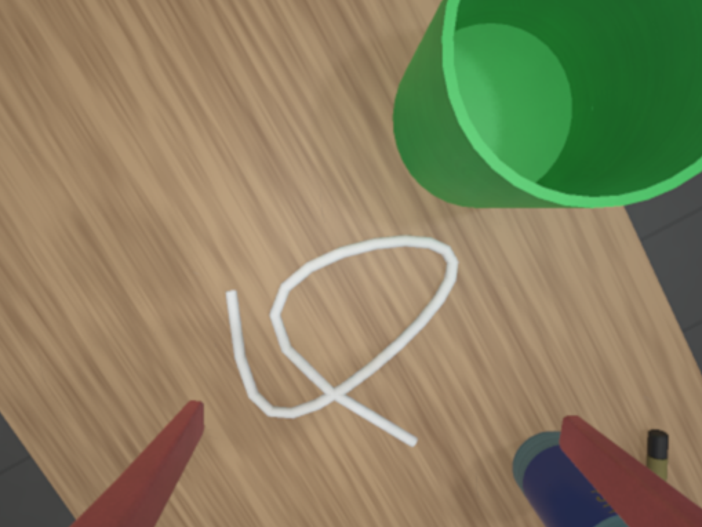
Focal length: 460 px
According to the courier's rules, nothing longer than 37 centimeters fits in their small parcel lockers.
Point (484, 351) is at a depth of 25.3 centimeters.
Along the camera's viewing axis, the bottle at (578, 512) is 20.1 centimeters out.
